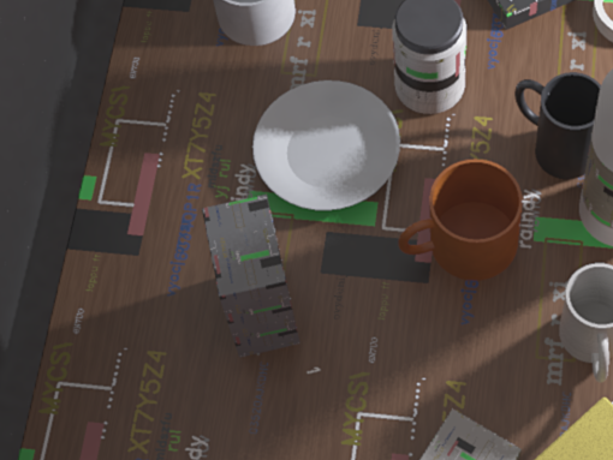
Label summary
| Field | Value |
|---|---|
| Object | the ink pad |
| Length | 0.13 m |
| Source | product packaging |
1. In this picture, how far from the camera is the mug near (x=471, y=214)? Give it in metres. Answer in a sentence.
The range from the camera to the mug near (x=471, y=214) is 1.62 meters.
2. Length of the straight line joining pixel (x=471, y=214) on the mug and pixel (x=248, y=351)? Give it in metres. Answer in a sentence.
The direct distance between pixel (x=471, y=214) on the mug and pixel (x=248, y=351) works out to 0.28 meters.
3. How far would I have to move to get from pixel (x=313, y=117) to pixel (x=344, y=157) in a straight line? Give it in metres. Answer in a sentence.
A straight line from pixel (x=313, y=117) to pixel (x=344, y=157) would be 0.06 meters long.
